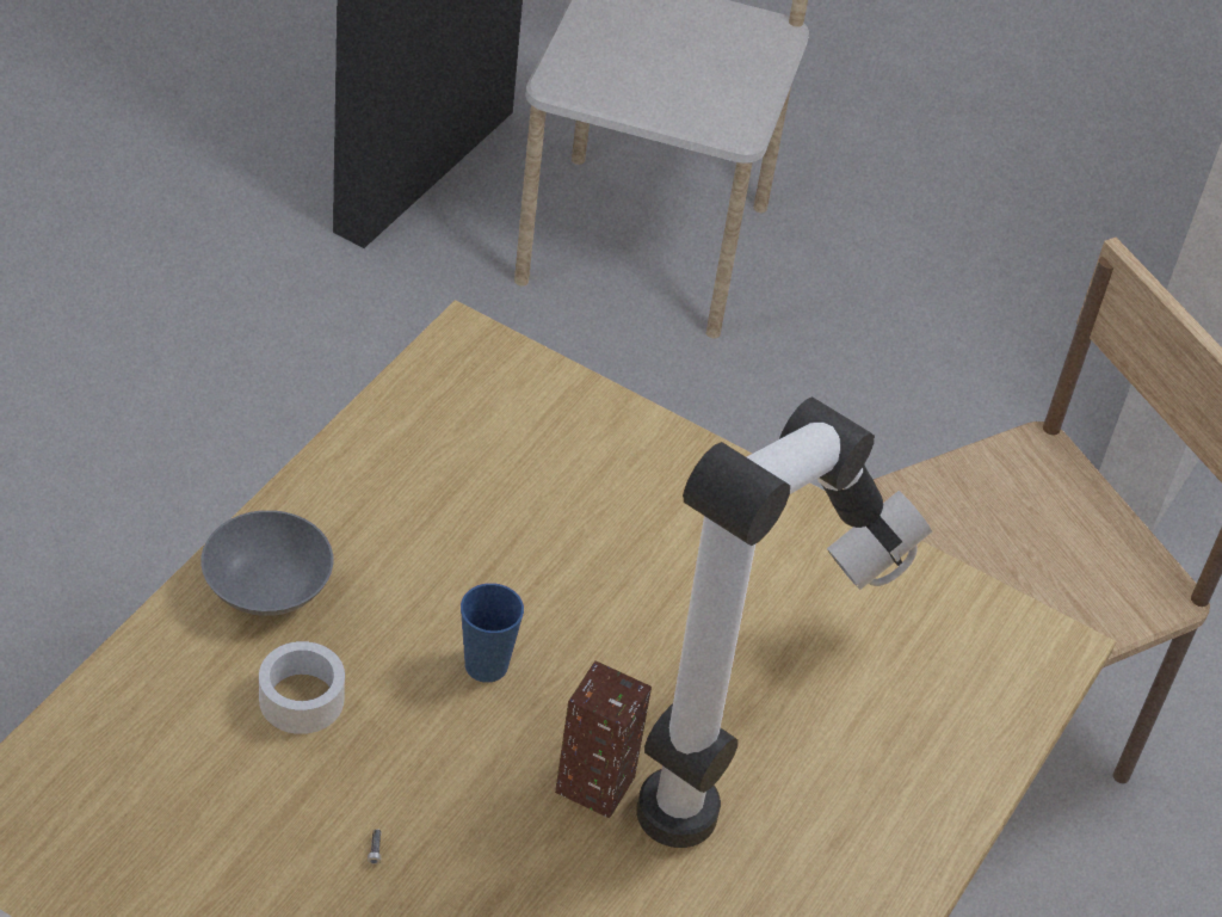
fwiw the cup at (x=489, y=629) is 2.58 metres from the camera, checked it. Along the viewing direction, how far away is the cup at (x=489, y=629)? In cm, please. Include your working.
Distance = 258.0 cm, as given
There's nothing to calculate: the depth is 258.0 cm.
